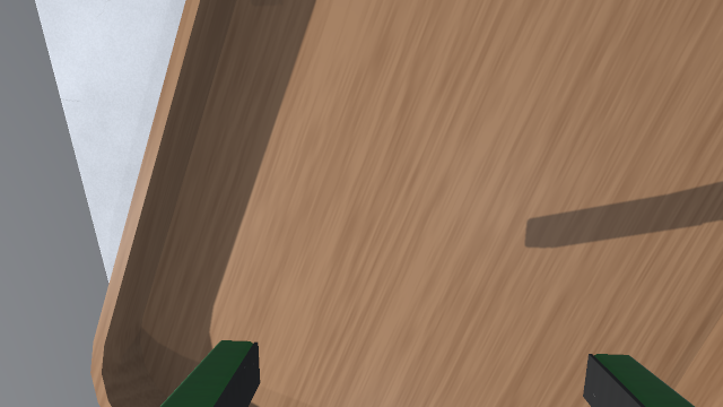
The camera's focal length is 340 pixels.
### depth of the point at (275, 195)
That's 5.4in.

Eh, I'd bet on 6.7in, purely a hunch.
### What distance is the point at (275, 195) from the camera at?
Its depth is about 5.4in.

